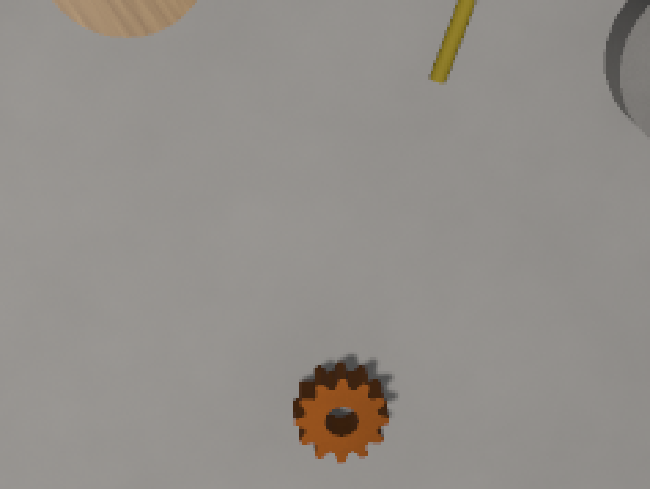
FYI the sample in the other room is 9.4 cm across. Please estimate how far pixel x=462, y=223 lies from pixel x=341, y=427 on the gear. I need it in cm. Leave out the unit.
9
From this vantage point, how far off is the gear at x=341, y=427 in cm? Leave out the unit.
46.3
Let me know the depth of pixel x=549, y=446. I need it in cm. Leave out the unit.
48
